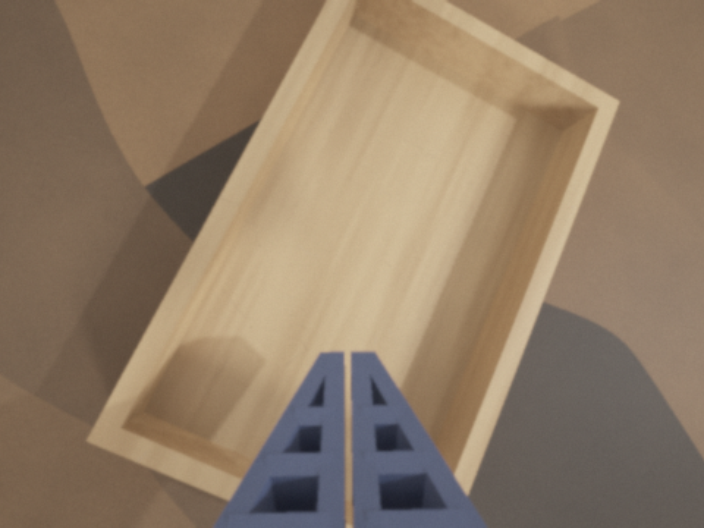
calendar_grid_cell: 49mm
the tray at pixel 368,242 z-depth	118mm
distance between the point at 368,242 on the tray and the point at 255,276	29mm
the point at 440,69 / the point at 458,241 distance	48mm
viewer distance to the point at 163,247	112mm
